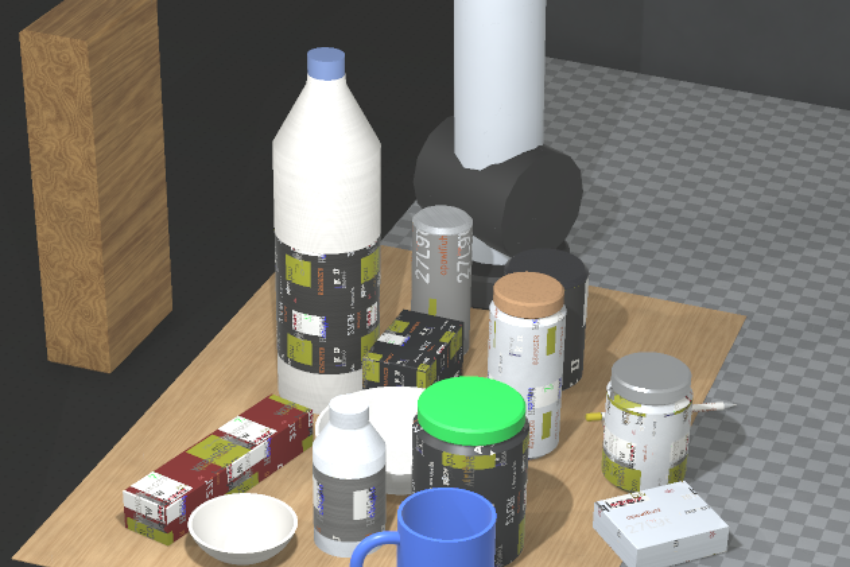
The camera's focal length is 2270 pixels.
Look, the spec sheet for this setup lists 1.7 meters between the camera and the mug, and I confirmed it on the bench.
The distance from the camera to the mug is 1.7 meters.
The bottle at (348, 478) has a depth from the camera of 1.77 meters.
